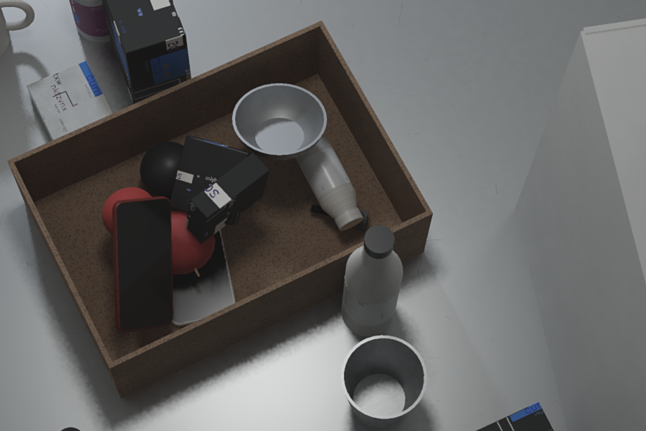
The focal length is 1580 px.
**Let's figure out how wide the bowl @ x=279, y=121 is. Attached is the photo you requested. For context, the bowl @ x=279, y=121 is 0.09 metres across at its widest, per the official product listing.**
0.09 metres.

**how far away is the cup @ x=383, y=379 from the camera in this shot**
Roughly 1.53 metres.

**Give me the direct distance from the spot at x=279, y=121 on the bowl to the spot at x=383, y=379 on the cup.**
Roughly 0.27 metres.

